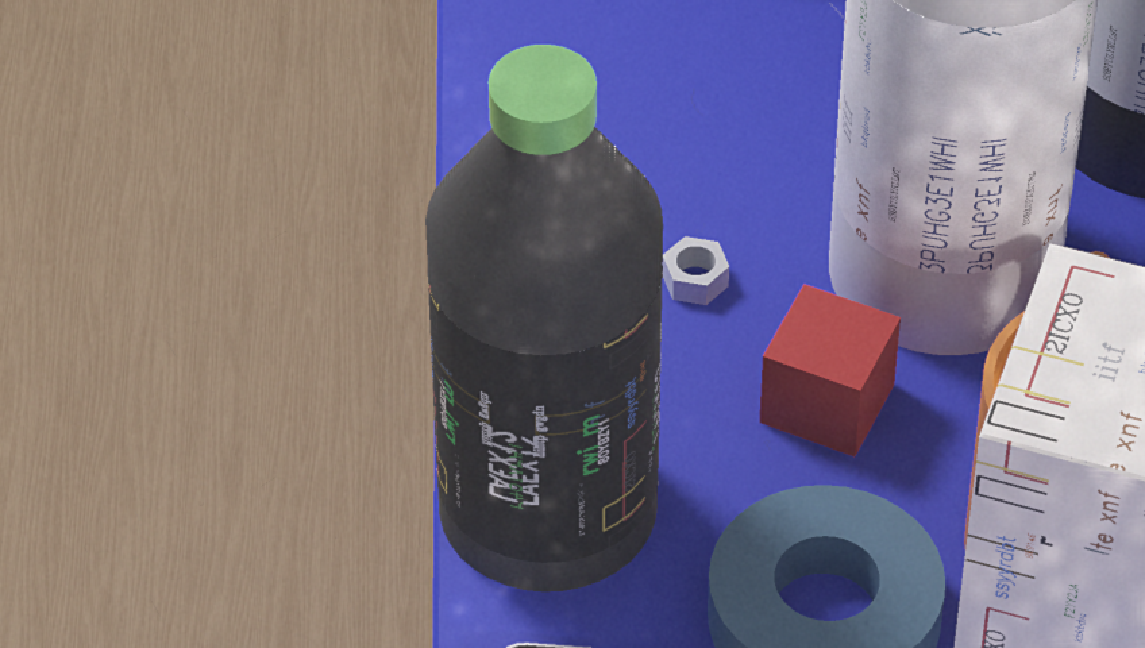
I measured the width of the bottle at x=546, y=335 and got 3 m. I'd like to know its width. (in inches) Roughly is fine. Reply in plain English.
Roughly 3 inches. The 3 m figure must have the wrong number or unit.
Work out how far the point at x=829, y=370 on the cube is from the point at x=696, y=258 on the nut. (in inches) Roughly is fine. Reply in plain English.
3 inches
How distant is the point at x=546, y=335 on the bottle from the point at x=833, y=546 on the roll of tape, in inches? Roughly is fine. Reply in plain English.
Approximately 5 inches.
